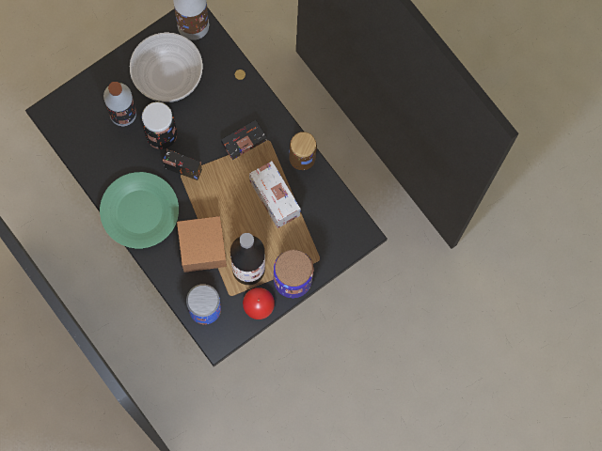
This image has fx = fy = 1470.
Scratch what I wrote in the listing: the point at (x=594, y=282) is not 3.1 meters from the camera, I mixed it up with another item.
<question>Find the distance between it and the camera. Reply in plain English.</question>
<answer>The camera is separated from the point at (x=594, y=282) by 4.37 meters.</answer>
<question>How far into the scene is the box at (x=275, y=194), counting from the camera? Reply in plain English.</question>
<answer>Seen from the camera, the box at (x=275, y=194) lies at a depth of 3.36 meters.</answer>
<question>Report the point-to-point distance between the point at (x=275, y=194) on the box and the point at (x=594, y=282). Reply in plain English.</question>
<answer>A string stretched from the point at (x=275, y=194) on the box to the point at (x=594, y=282) would measure 1.4 meters.</answer>
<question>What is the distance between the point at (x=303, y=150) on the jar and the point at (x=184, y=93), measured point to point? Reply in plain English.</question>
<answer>Straight-line distance, the point at (x=303, y=150) on the jar to the point at (x=184, y=93): 0.34 meters.</answer>
